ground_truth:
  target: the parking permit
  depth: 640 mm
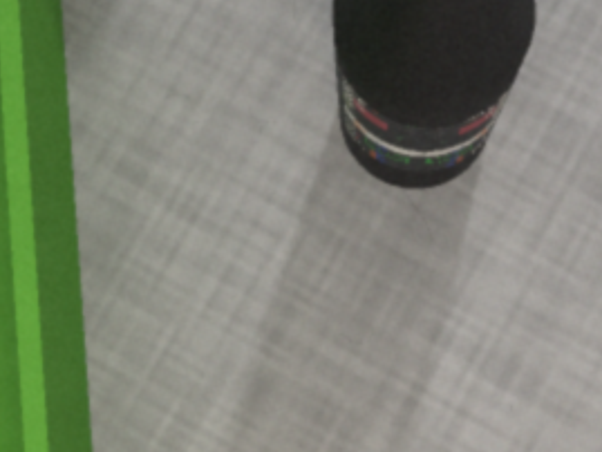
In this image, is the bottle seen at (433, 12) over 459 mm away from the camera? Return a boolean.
false
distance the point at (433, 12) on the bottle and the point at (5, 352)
Just about 254 mm.
